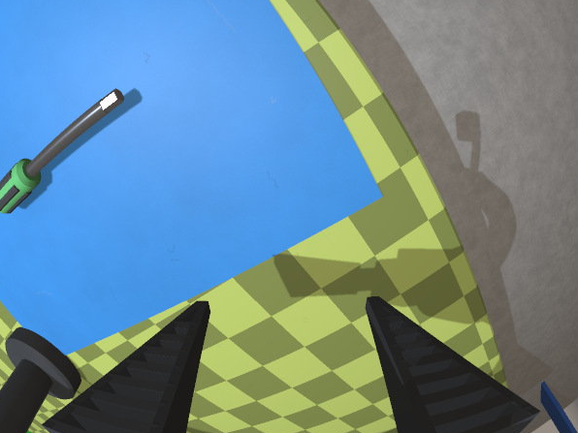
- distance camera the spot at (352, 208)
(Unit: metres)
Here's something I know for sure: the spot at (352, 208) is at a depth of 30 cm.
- According to the information above, 0.3 metres.
